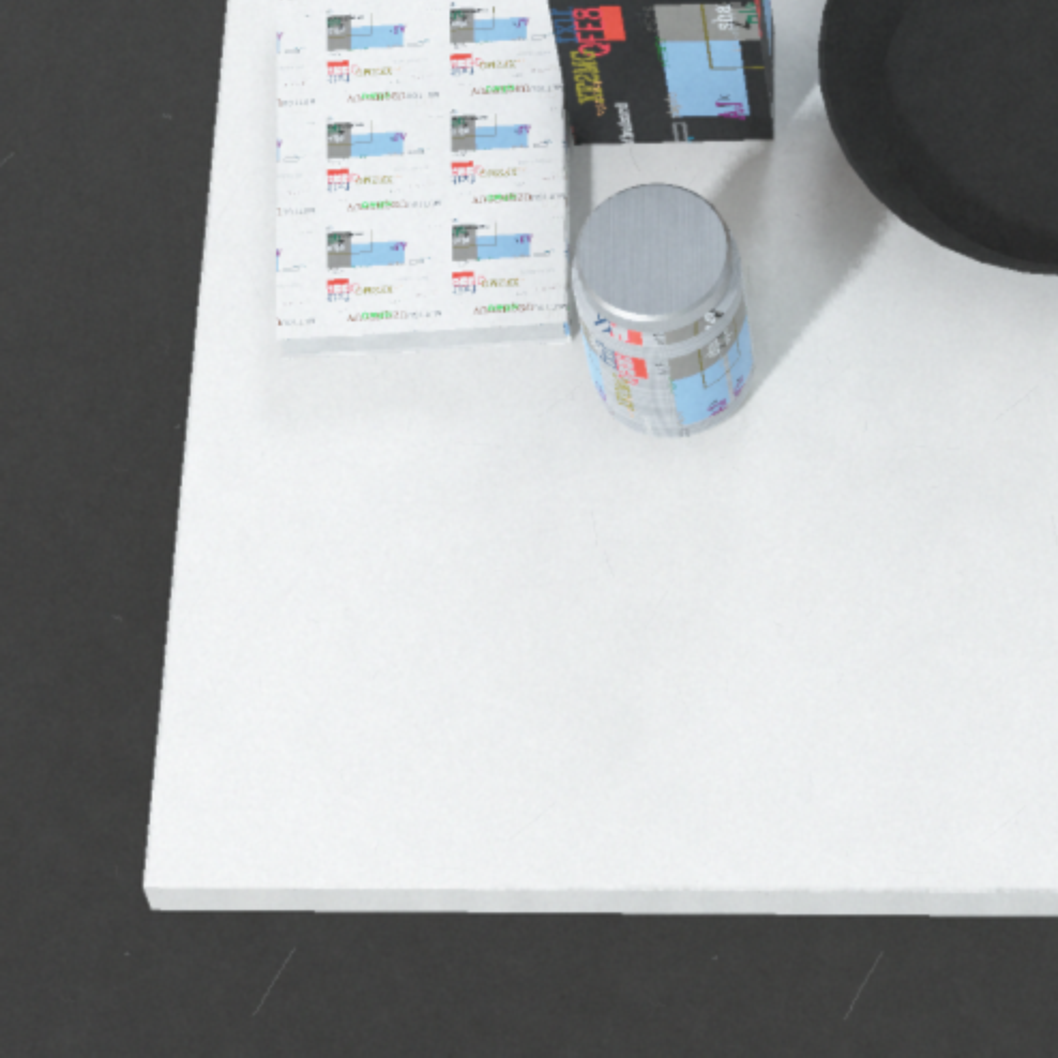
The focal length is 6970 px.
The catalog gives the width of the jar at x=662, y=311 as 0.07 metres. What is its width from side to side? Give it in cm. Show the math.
Actual span = 7.0 cm (as stated)
So the width is 7.0 cm.
